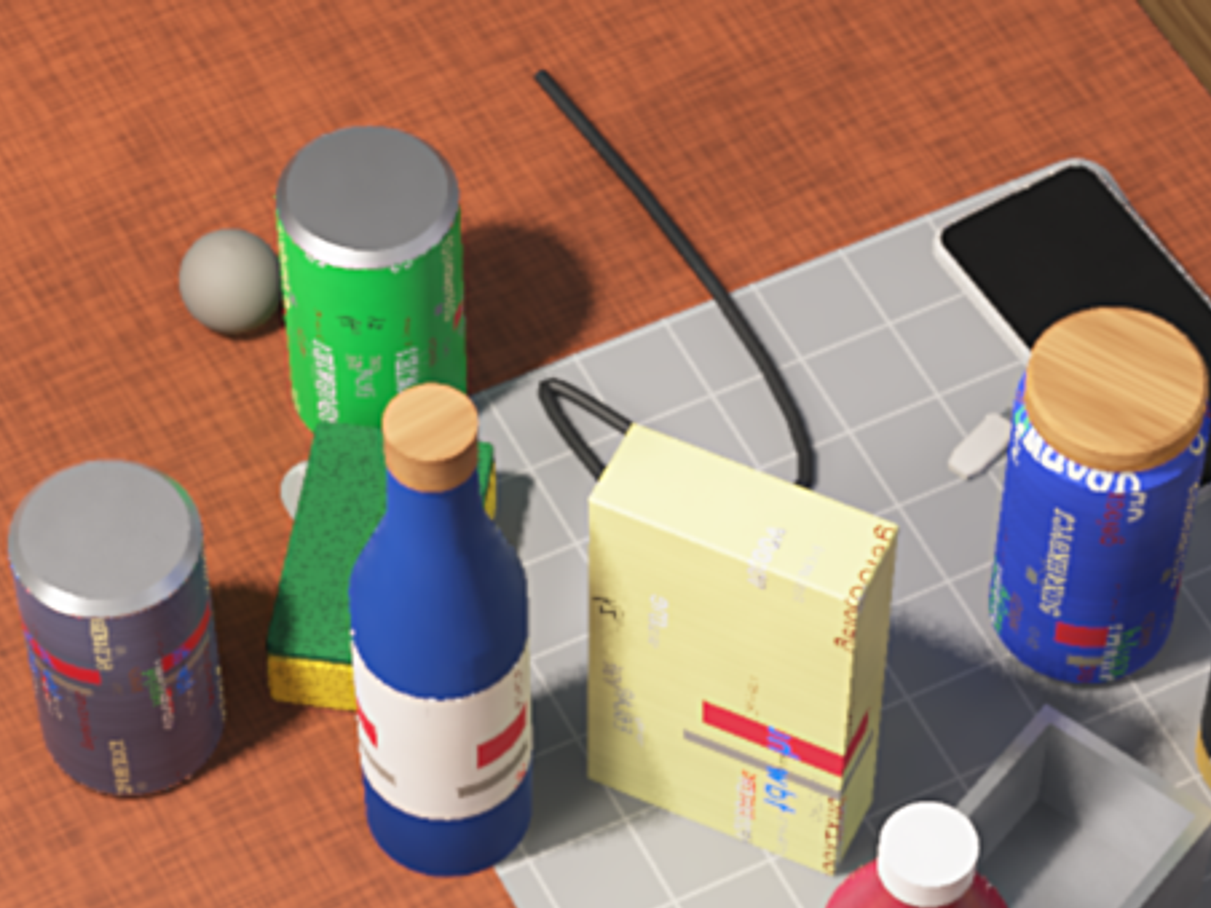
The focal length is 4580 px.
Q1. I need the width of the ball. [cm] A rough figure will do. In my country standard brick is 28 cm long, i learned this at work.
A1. 4 cm

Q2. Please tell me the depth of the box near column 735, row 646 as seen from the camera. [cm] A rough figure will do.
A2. 155 cm

